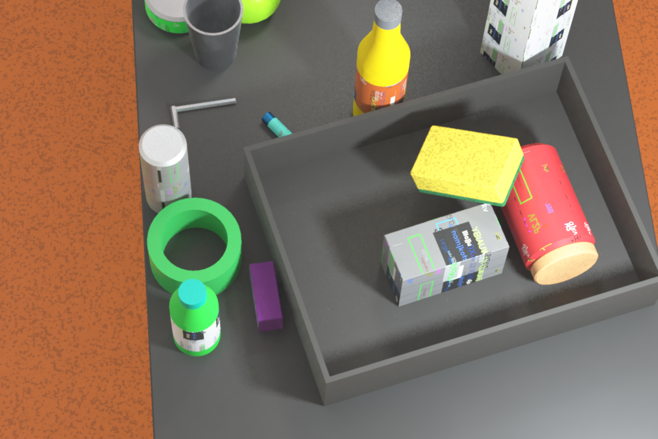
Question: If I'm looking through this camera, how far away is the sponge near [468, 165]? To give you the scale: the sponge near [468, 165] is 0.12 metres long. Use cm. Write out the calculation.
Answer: Physical size = 12.0 cm (given)
Edges: (417, 156), (517, 174)
Apparent size = √((517 - 417)² + (174 - 156)²) = 102 px
Focal length ≈ 1790 px
Depth = focal length × physical size / apparent size = 1790 × 12.0 / 102 = 210.6 cm
